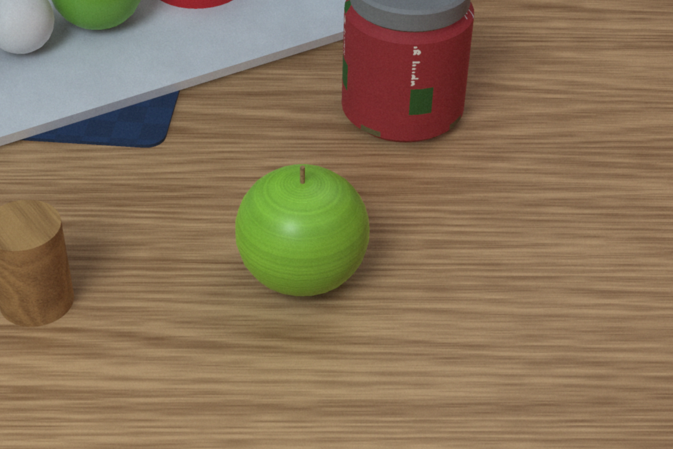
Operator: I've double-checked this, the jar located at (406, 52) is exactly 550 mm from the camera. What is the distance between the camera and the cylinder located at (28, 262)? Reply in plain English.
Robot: The scene depth at the cylinder located at (28, 262) is 470 mm.
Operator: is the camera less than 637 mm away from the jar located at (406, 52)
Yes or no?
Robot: yes
